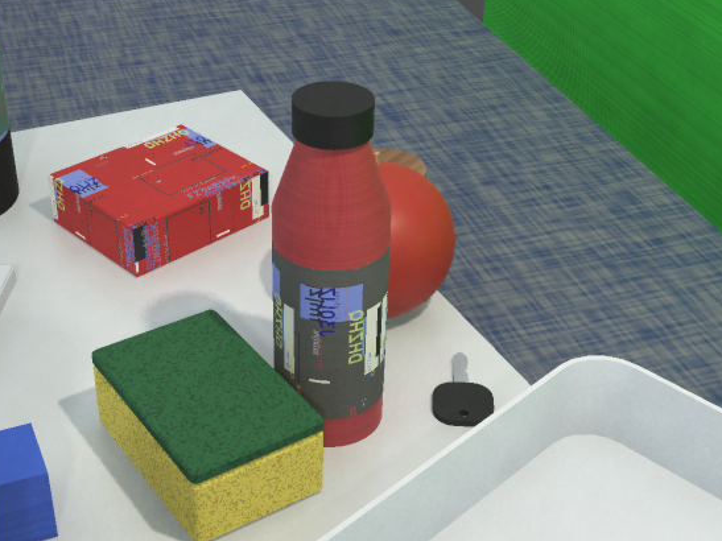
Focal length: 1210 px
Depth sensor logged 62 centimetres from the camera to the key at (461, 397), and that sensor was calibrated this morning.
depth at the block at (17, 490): 51.3 centimetres
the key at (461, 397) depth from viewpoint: 62 centimetres
